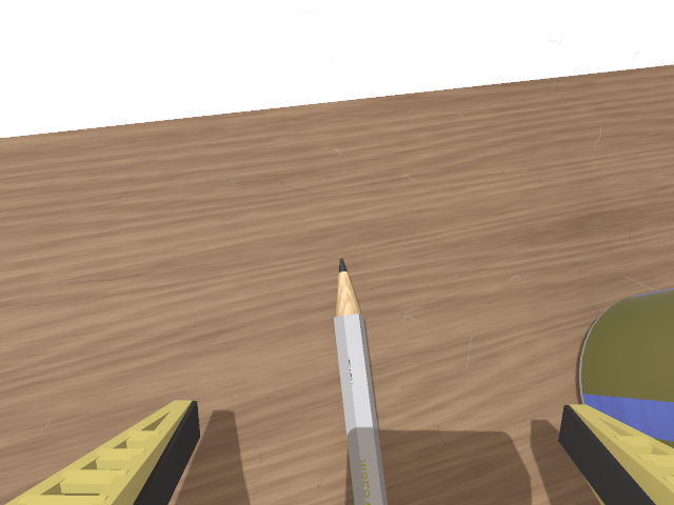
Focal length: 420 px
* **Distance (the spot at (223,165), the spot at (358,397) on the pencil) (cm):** 8.5
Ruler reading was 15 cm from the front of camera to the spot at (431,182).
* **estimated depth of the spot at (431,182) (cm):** 15
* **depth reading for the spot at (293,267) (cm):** 13.3
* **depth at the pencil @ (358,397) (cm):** 11.8
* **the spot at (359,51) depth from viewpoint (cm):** 16
